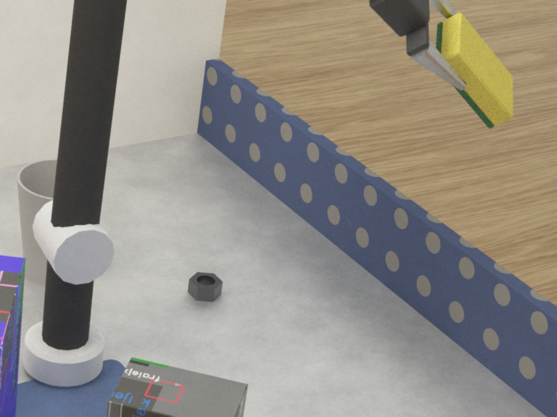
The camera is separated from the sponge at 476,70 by 1.47 meters.
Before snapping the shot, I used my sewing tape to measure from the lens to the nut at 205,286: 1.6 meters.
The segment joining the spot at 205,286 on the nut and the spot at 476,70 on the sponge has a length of 0.38 meters.
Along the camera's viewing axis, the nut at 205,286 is 1.6 meters out.
